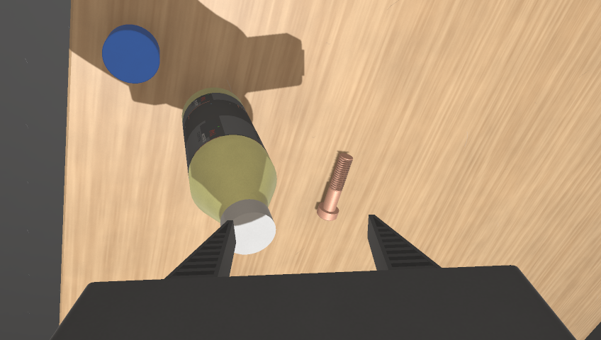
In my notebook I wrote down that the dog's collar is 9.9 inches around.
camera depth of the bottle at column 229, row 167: 9 inches
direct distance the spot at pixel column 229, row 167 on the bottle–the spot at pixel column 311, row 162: 7.5 inches
